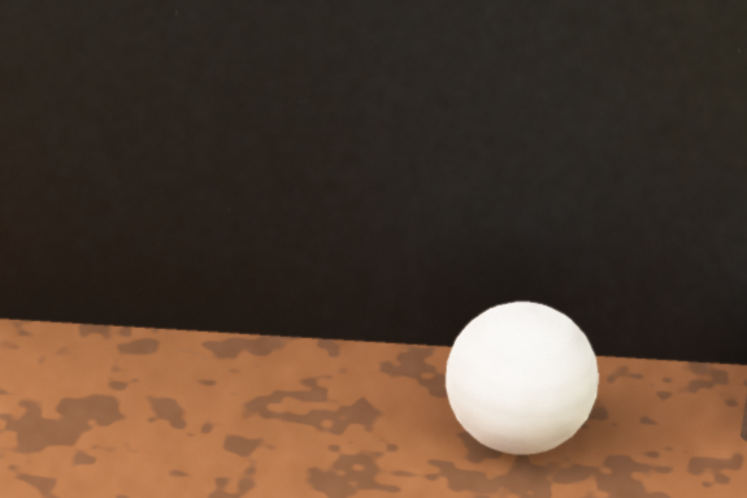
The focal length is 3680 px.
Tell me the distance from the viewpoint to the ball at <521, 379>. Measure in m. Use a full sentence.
Relative to the camera, the ball at <521, 379> sits at a depth of 0.638 meters.

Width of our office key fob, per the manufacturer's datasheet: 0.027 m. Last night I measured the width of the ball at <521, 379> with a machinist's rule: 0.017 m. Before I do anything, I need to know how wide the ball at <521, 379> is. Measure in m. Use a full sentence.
Width-wise, the ball at <521, 379> comes in at 0.017 meters.

